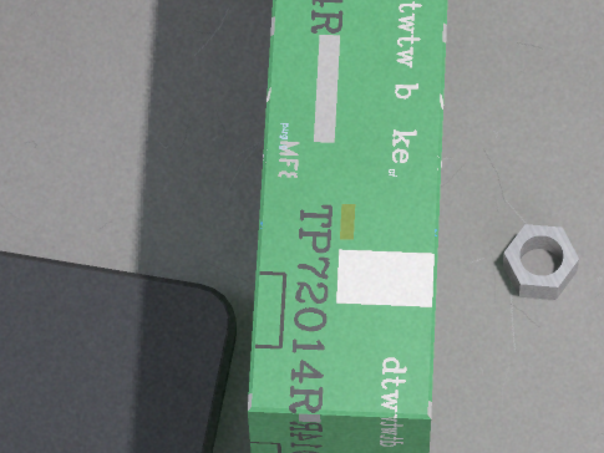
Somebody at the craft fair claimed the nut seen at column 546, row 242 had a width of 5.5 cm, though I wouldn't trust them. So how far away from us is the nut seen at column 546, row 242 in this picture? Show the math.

Actual size: about 1.8 cm
Edge pixels: (503, 258), (576, 265)
Size in pixels = sqrt((576 - 503)^2 + (265 - 258)^2) = 73 px
Focal length: about 3360 px
Distance = focal length * actual size / size in pixels = 3360 * 1.8 / 73 = 82.8 cm
